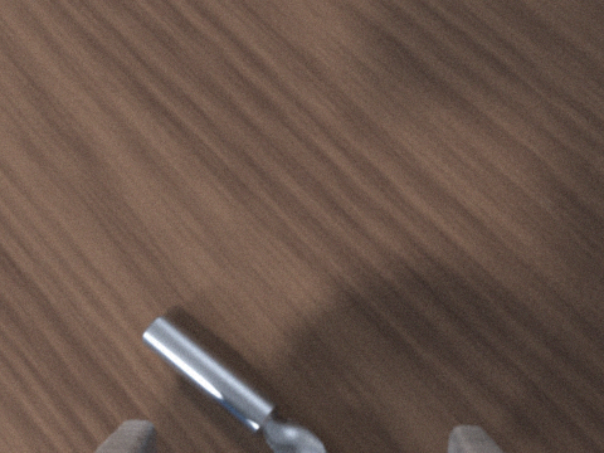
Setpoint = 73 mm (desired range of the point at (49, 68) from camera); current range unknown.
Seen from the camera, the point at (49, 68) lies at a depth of 154 mm.
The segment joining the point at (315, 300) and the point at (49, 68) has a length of 80 mm.
